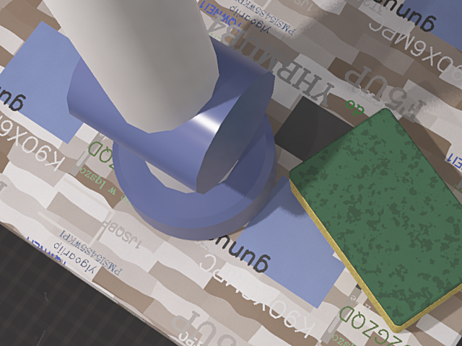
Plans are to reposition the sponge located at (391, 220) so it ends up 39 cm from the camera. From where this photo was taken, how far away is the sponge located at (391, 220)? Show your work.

Real size ≈ 6.5 cm
Endpoints: (339, 256), (443, 181)
Size in the image = √((443 - 339)² + (256 - 181)²) = 128 px
Focal length ≈ 1230 px
Distance from the camera = focal length × real size / size in the image = 1230 × 6.5 / 128 = 62.5 cm
